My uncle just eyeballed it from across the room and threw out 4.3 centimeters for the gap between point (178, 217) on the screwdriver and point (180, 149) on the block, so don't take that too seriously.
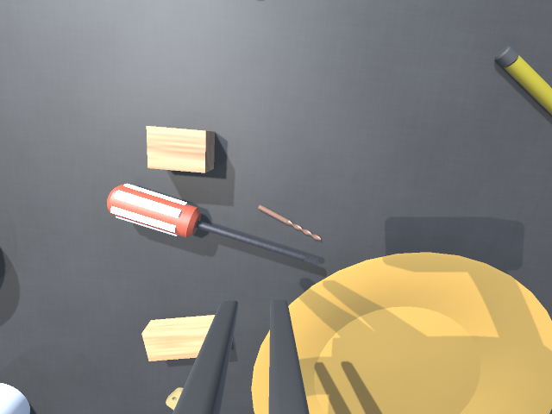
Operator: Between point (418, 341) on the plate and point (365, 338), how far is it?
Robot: 4.1 centimeters
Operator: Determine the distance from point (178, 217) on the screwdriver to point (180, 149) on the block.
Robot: 4.2 centimeters
